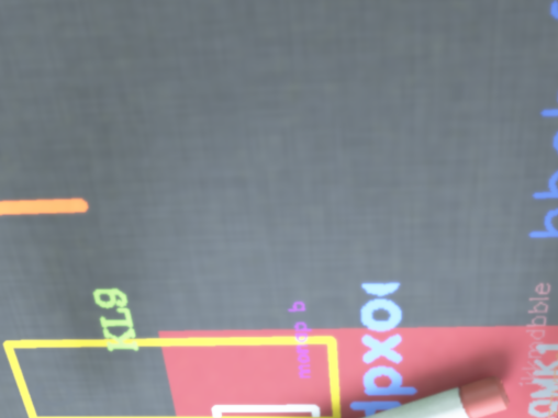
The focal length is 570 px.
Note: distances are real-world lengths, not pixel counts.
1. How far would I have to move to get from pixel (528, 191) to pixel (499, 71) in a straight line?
about 0.024 m
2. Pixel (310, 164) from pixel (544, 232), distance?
about 0.048 m
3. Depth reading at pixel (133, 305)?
about 0.129 m
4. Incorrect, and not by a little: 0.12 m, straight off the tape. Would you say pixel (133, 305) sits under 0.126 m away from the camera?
yes
